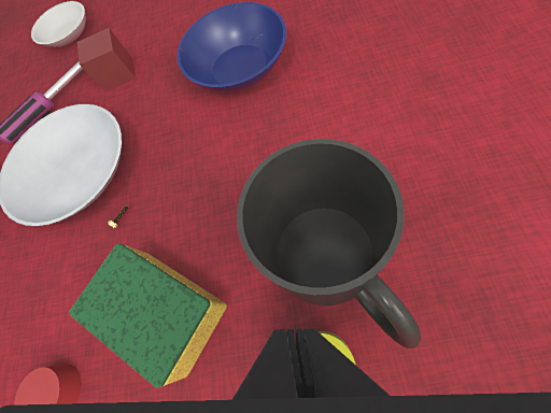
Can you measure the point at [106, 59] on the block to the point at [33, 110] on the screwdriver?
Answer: ~0.108 m
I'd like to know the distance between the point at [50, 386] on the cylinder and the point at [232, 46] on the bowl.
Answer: ~0.352 m
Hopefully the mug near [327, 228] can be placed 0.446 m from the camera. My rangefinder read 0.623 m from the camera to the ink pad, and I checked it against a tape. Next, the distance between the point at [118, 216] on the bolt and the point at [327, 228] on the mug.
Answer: ~0.192 m
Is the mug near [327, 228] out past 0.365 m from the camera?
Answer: nope
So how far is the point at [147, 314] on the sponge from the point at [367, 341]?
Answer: ~0.152 m
